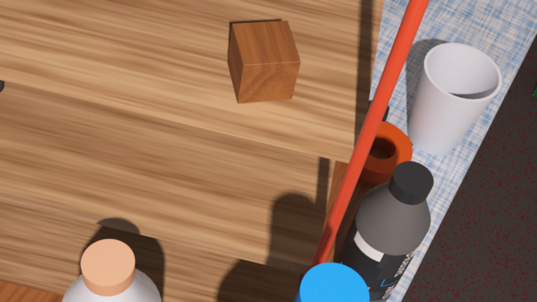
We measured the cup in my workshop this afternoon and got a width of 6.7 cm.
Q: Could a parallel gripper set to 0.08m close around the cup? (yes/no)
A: Yes
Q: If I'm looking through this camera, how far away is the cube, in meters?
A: 0.384m
